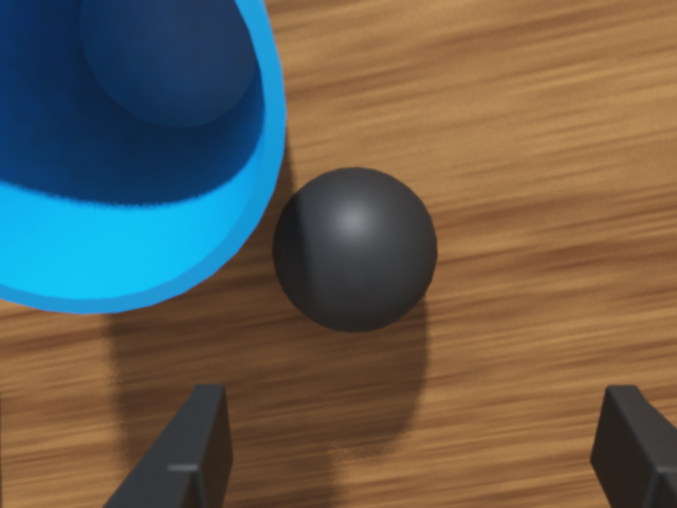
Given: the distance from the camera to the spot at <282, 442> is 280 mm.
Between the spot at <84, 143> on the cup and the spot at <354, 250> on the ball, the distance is 86 mm.
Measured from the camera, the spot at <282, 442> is 280 mm away.
